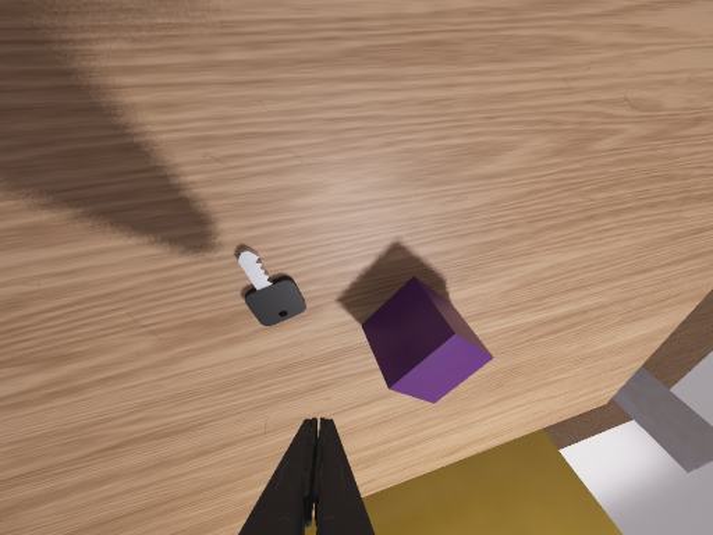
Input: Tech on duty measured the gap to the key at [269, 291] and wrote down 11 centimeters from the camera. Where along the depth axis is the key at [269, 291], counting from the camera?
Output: 11 centimeters.
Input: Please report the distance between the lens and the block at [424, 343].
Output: 11.4 centimeters.
